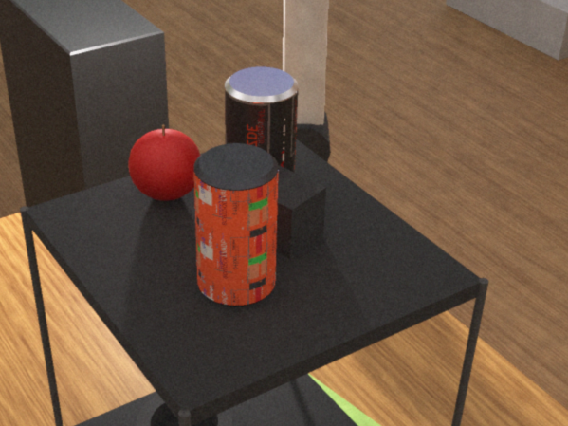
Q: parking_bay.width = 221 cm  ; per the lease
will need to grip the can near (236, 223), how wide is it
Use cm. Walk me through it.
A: Depth ≈ 75.5 cm
Endpoints: (195, 224), (276, 224)
Size in the image = 276 − 195 = 81 px
Focal length ≈ 960 px
Real size = depth × size in the image ÷ focal length = 75.5 × 81 ÷ 960 = 6.4 cm
